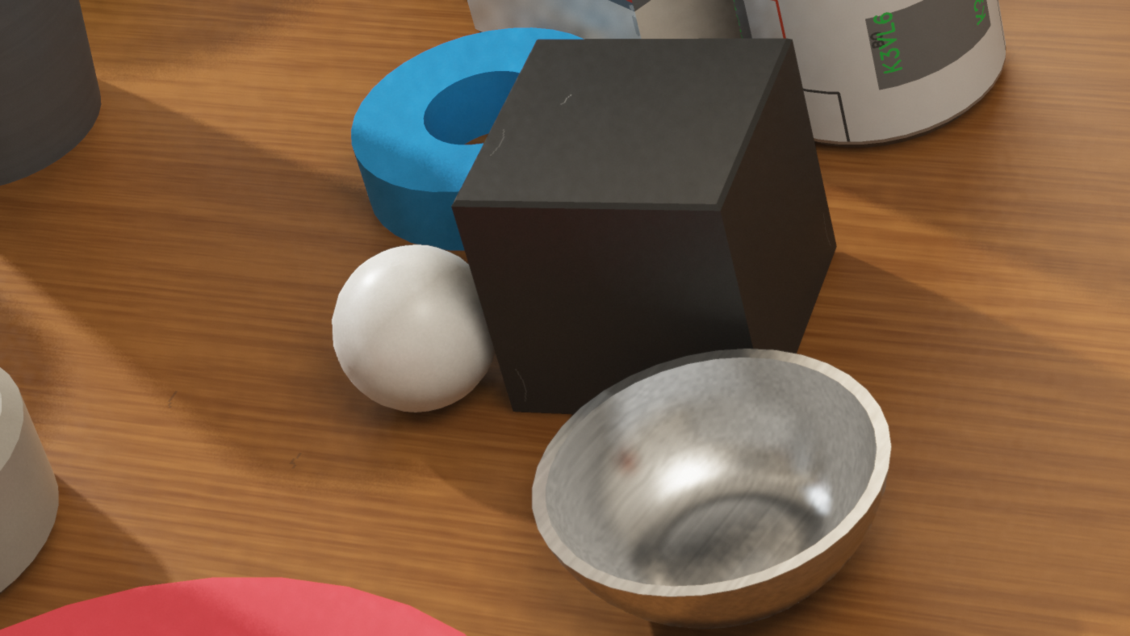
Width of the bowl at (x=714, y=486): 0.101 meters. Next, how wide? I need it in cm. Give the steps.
True size: about 10.1 cm (from the question)
So the width is 10.1 cm.
